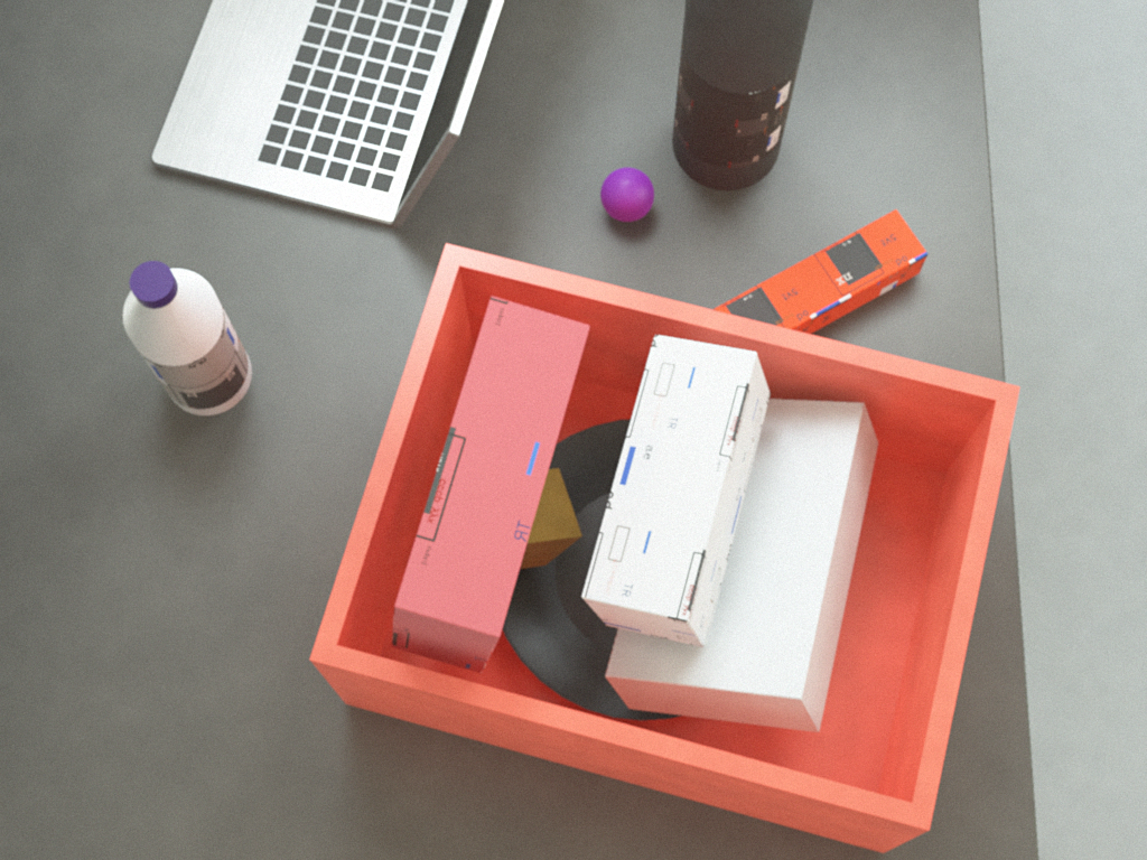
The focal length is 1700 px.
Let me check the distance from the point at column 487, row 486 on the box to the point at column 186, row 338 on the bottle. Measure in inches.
That's roughly 11.4 inches.
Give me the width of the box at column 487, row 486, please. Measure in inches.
Roughly 2.5 inches.
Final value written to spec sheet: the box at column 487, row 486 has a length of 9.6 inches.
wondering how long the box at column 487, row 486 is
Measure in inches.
You said it's 9.6 inches.
